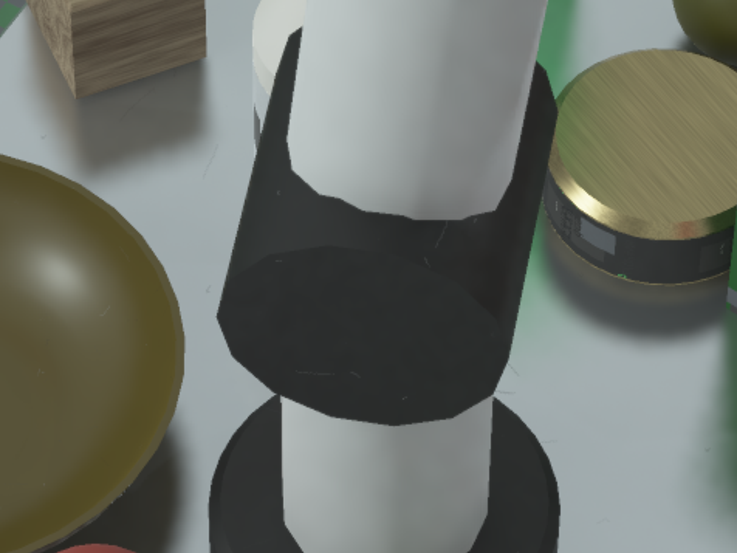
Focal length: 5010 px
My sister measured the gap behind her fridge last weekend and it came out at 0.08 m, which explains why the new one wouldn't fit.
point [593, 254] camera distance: 1.75 m
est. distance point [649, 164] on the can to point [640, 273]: 0.04 m
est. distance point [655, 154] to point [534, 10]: 0.33 m
